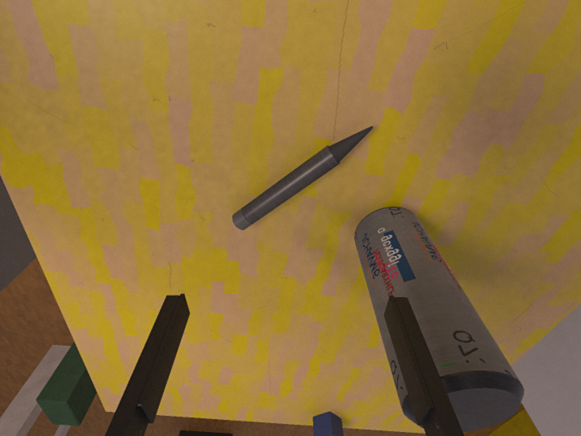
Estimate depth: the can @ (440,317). 14.2 cm
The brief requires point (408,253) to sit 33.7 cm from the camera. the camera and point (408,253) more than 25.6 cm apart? no
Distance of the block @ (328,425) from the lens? 41.8 cm
